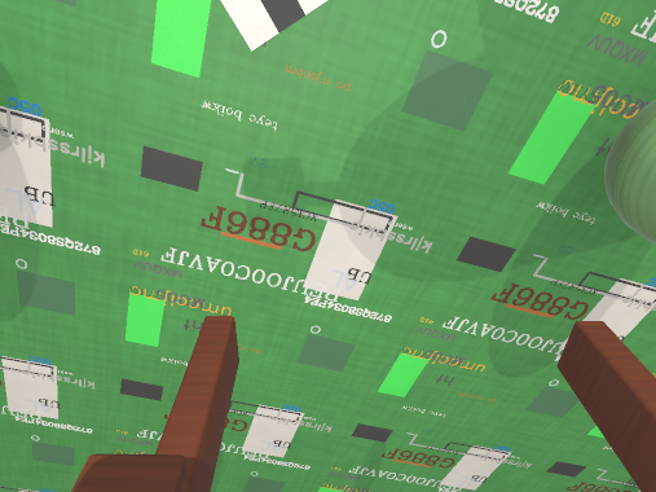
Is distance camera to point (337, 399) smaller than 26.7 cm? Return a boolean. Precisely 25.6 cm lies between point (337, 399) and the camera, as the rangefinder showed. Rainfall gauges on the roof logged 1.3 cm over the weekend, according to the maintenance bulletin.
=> true
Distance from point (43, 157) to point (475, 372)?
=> Straight line: 24.9 cm.
